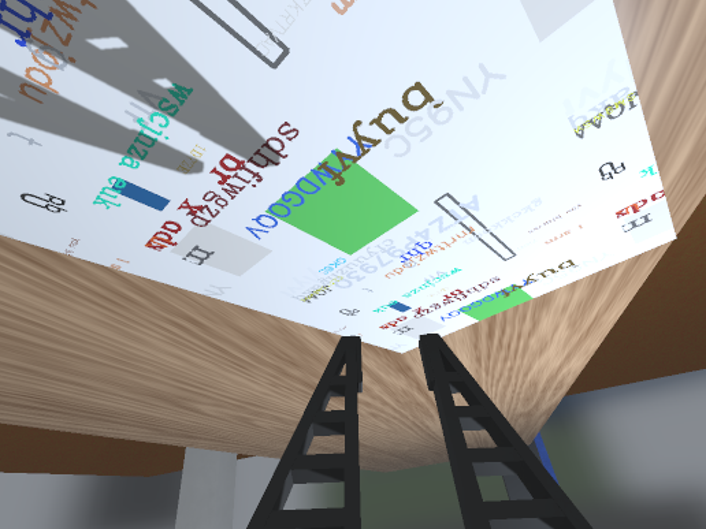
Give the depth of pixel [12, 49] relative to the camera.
approximately 0.096 meters

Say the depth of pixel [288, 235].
approximately 0.17 meters

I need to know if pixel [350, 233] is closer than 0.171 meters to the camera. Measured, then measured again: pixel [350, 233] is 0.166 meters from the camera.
yes

